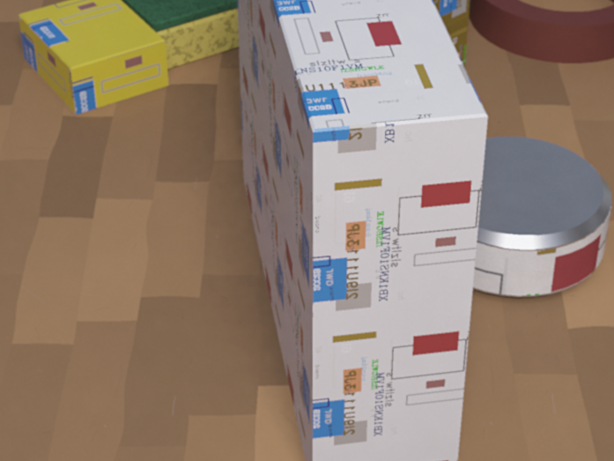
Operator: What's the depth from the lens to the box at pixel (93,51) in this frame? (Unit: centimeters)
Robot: The camera is separated from the box at pixel (93,51) by 76.1 cm.
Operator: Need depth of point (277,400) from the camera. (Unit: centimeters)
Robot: Along the camera's viewing axis, point (277,400) is 59.7 cm out.
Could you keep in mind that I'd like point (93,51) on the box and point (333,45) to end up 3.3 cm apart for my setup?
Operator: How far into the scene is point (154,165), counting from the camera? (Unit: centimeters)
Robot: Point (154,165) is at a depth of 73 cm.
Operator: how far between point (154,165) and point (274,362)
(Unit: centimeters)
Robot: The distance from point (154,165) to point (274,362) is 15.8 cm.
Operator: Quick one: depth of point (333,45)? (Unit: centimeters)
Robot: The distance between the lens and point (333,45) is 49.5 cm.
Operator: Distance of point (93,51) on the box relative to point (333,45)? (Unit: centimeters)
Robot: In the real scene, point (93,51) on the box and point (333,45) are separated by 29.3 cm, point to point.
